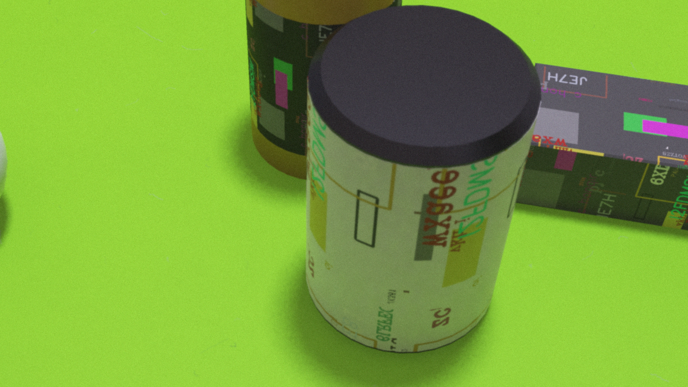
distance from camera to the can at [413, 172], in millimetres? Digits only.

297

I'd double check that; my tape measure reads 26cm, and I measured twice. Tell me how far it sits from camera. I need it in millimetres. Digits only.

260

